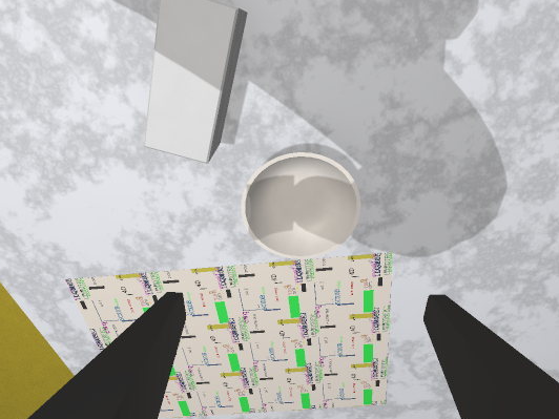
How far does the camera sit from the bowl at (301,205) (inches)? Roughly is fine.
approximately 11 in
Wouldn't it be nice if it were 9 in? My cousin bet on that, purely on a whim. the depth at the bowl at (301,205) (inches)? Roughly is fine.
approximately 11 in
